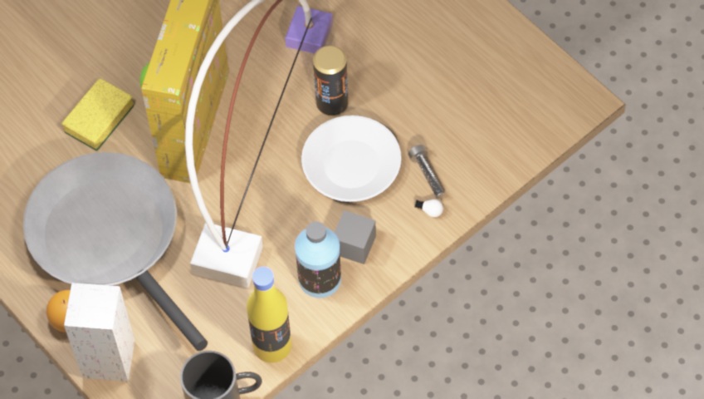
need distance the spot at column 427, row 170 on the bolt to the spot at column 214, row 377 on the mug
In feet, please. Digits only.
1.6
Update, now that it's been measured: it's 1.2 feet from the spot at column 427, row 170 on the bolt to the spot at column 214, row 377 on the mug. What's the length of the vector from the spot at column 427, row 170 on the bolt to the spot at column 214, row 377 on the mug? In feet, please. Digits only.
1.2
